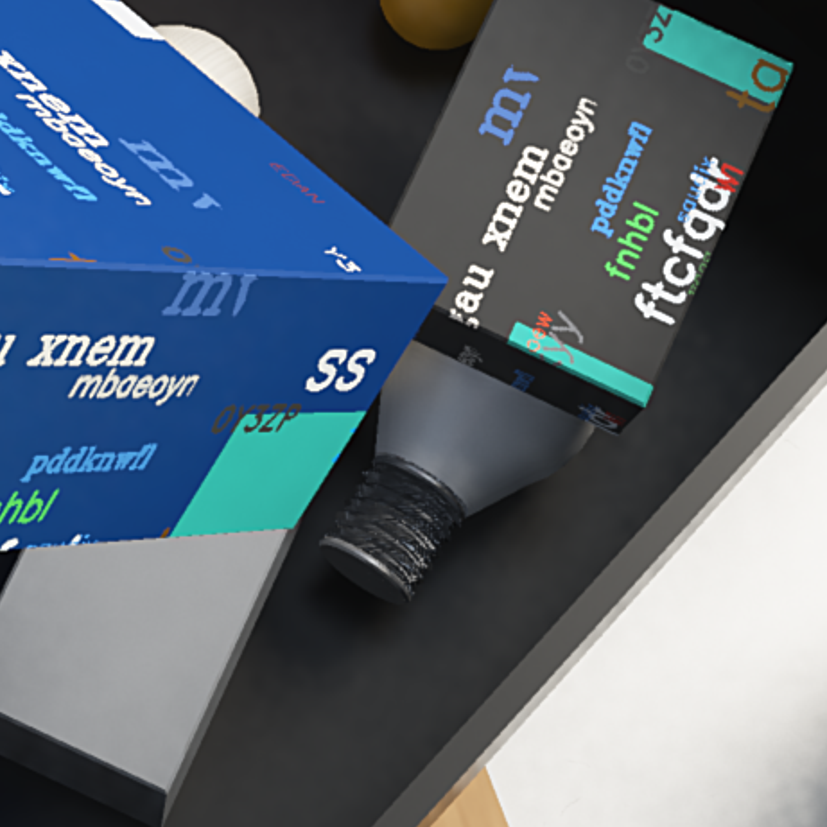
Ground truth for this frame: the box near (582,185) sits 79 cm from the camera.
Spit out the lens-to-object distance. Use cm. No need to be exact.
79 cm
